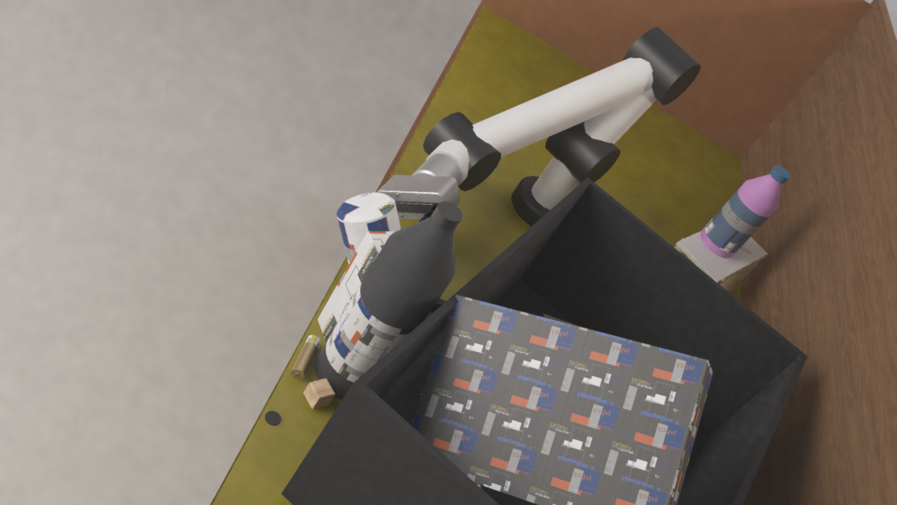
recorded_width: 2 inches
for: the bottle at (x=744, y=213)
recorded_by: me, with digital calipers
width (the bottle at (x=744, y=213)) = 2 inches.
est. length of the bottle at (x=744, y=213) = 6 inches.
